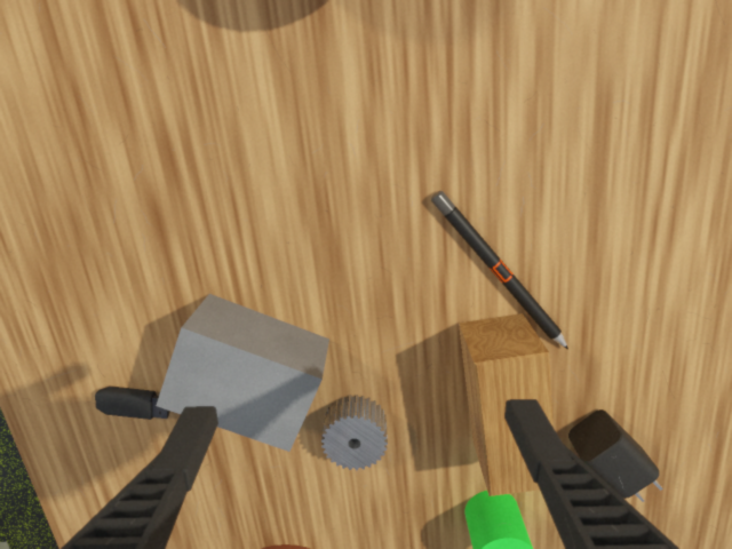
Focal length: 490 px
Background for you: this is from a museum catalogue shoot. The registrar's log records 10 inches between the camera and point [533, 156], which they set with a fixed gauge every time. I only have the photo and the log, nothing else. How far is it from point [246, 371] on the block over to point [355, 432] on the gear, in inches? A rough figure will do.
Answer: 3 inches
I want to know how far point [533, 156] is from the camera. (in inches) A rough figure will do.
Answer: 10 inches
